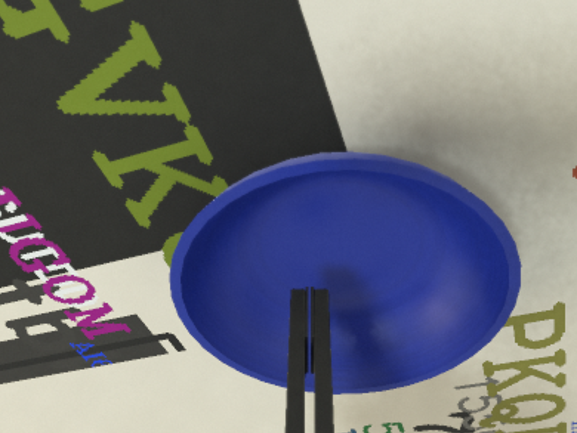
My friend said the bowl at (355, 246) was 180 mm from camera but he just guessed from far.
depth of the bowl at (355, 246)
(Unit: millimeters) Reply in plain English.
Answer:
I'd say 156 mm.
